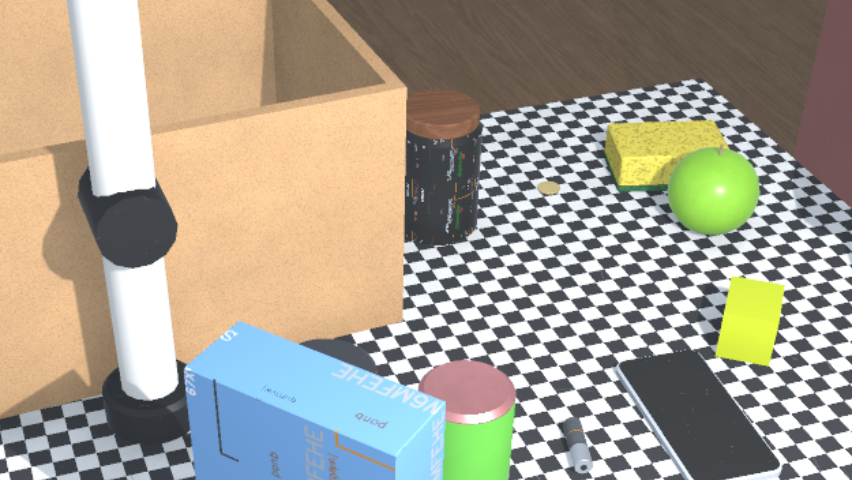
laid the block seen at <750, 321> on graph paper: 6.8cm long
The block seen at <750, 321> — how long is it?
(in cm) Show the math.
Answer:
Actual size: about 6.8 cm, as given
There's nothing to calculate: the length is 6.8 cm.
